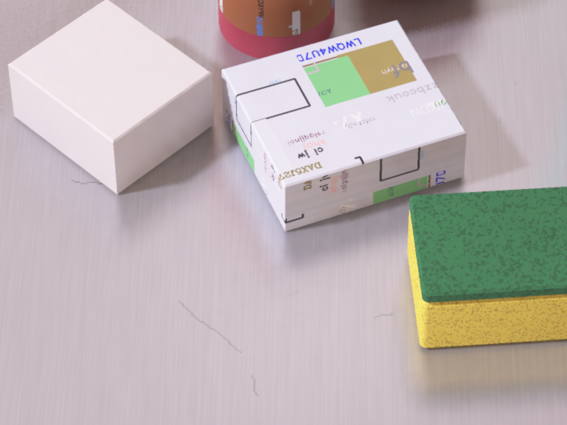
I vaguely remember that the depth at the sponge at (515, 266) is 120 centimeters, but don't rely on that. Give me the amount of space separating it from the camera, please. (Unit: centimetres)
103.8
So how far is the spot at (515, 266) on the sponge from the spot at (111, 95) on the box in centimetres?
19.8
